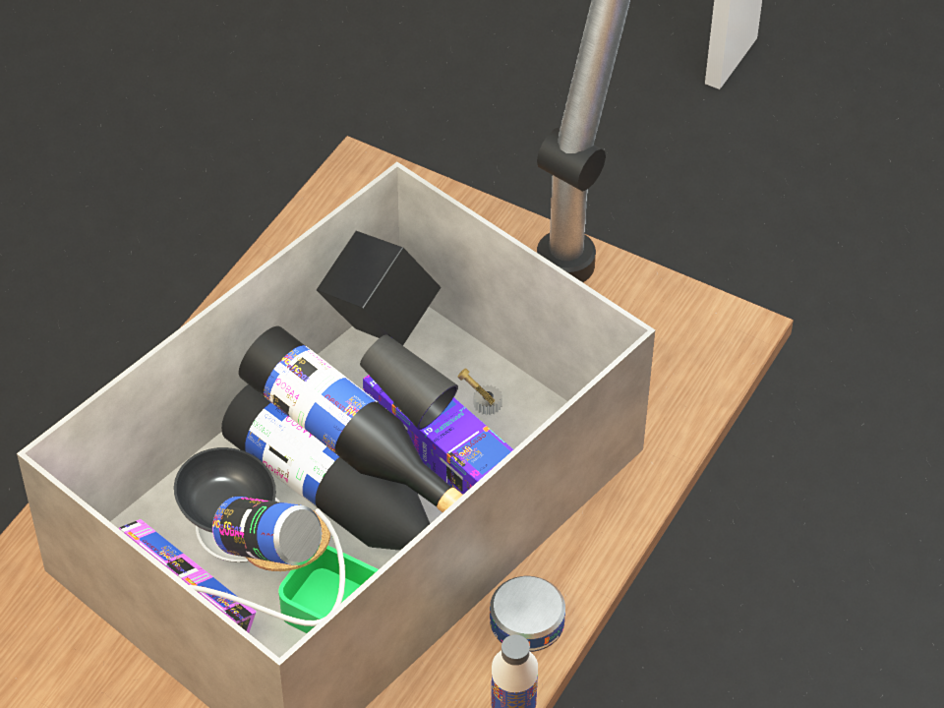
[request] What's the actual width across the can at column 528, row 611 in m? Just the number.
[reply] 0.08
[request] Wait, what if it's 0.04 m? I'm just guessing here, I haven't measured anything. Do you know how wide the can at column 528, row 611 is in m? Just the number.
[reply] 0.08
